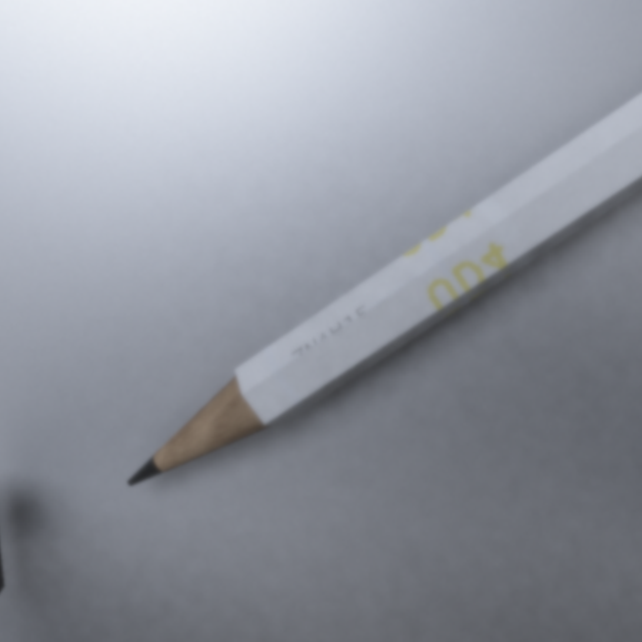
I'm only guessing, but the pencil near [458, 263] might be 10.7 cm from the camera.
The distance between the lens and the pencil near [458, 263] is 9 cm.
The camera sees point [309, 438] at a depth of 10.6 cm.
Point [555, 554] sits 10.9 cm from the camera.
